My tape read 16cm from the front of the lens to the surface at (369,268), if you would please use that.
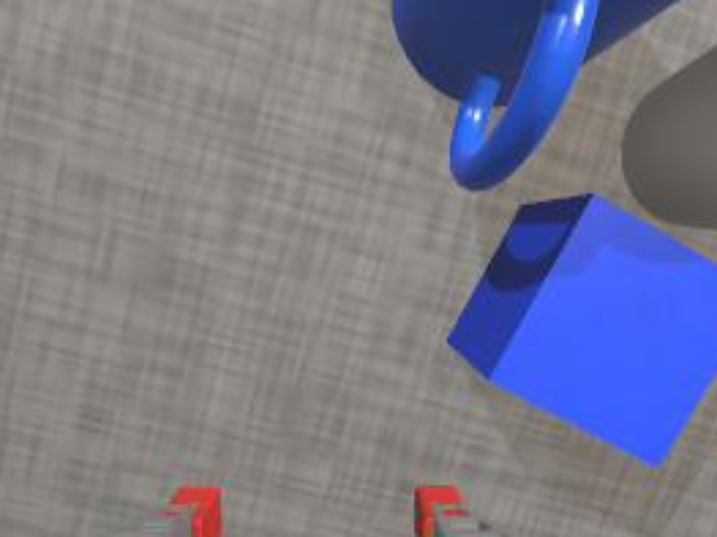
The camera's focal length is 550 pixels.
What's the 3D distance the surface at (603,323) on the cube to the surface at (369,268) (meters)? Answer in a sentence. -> I get 0.066 m.
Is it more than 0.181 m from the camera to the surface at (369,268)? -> Nope
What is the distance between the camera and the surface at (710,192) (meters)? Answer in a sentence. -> That's 0.123 m.
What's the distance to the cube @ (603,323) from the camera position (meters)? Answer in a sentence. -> It's 0.118 m away.
